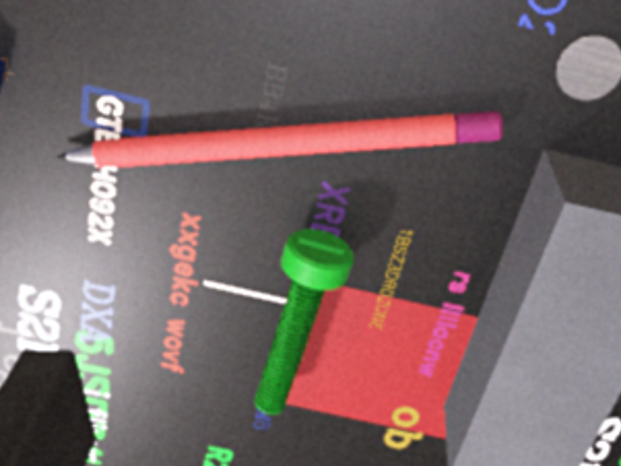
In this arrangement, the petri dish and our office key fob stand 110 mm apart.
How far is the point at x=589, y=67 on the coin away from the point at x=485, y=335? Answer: Approximately 93 mm
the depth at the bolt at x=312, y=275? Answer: Approximately 245 mm
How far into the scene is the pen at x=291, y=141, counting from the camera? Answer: Approximately 238 mm
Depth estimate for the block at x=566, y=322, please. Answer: Approximately 229 mm
